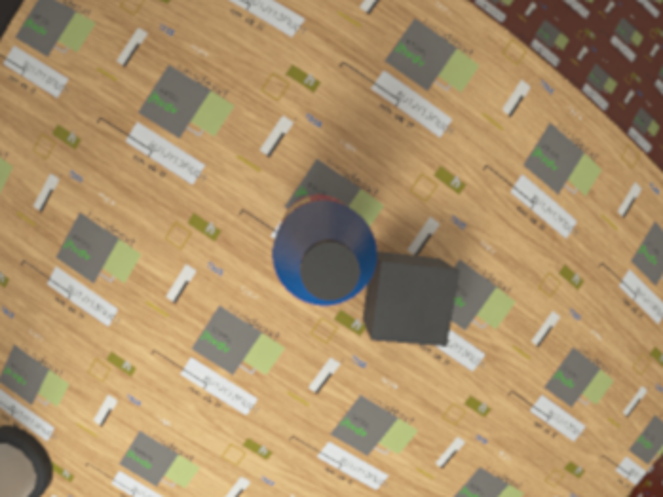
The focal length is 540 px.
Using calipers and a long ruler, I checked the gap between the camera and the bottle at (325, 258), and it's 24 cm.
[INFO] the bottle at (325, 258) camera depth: 24 cm
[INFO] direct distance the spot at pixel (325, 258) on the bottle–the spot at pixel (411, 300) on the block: 14 cm
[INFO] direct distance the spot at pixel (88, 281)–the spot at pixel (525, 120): 38 cm
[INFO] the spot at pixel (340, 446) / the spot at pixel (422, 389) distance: 9 cm
